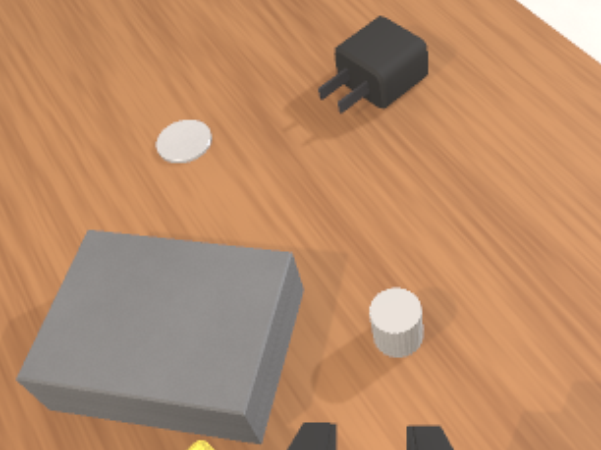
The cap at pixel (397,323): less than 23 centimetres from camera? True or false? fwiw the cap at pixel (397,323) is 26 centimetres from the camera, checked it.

False

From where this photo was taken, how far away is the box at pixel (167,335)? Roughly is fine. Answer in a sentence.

The scene depth at the box at pixel (167,335) is 26 centimetres.

